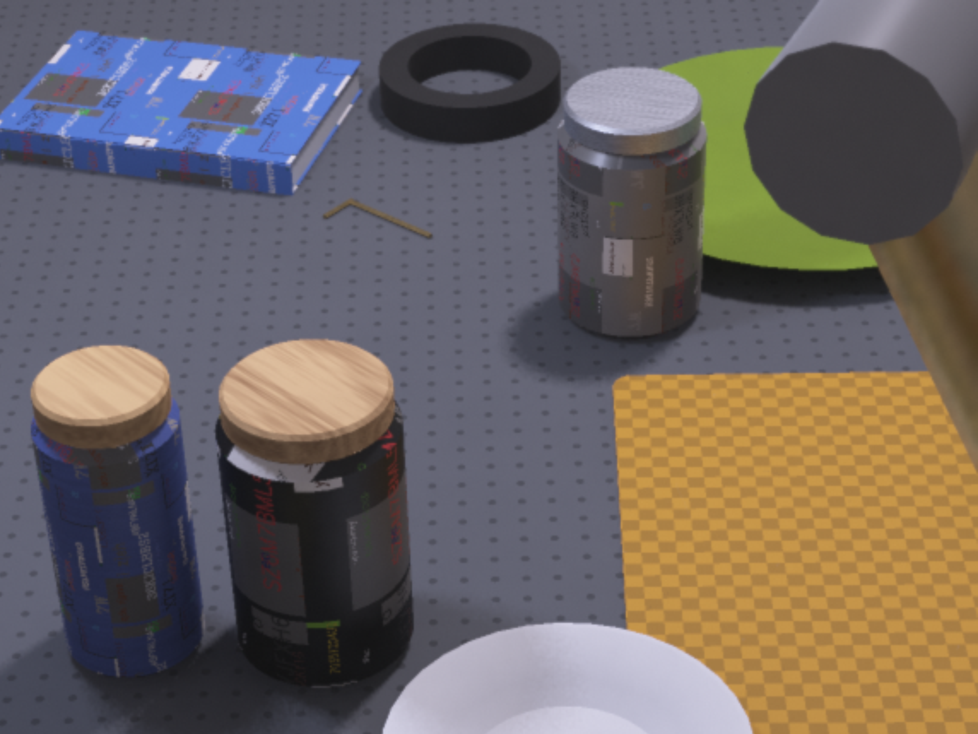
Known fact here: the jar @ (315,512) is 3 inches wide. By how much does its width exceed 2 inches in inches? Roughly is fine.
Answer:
Going by the figure you gave, it's 1 inch.
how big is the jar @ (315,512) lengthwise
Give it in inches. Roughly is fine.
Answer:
The true length of the jar @ (315,512), not its pixel size, is 6 inches.
